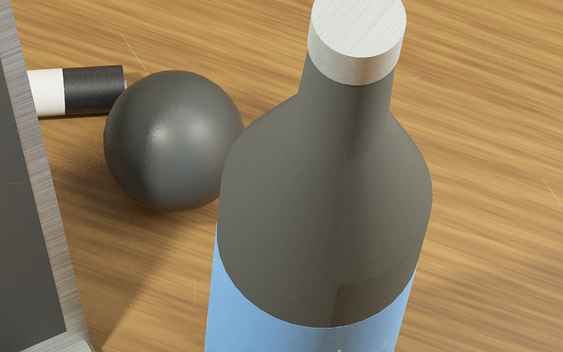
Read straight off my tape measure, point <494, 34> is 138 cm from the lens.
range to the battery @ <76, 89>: 131 cm
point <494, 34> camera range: 138 cm
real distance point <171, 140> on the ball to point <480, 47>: 22 cm
